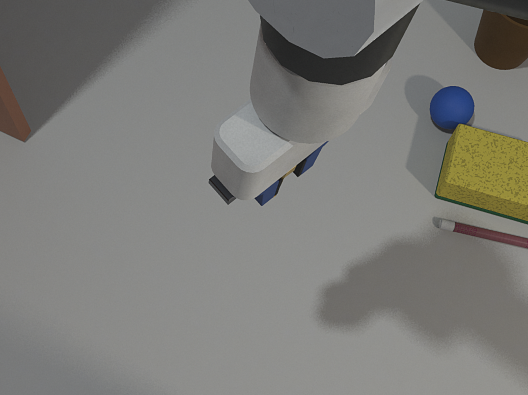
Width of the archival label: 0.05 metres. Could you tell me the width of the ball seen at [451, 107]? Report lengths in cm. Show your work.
Depth: about 74.0 cm
Edges: (429, 107), (474, 107)
Apparent span = 474 - 429 = 45 px
Focal length: about 760 px
Physical span = depth * apparent span / focal length = 74.0 * 45 / 760 = 4.4 cm
